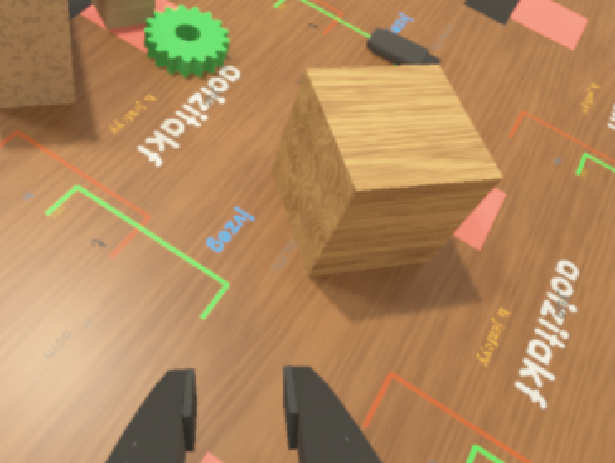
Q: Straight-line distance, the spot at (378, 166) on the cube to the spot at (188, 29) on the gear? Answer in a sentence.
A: The Euclidean distance from the spot at (378, 166) on the cube to the spot at (188, 29) on the gear measures 0.16 m.
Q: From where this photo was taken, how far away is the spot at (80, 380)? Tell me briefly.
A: The spot at (80, 380) is at a depth of 0.204 m.
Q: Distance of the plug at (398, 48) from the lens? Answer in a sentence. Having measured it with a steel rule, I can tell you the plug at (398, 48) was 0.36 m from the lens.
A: The z-distance from the camera to the plug at (398, 48) is 0.36 m.
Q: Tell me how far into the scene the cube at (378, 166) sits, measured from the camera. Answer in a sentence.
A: The camera sees the cube at (378, 166) at a depth of 0.222 m.
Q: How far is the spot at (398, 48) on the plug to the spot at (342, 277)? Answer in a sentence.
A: The direct distance between the spot at (398, 48) on the plug and the spot at (342, 277) works out to 0.163 m.
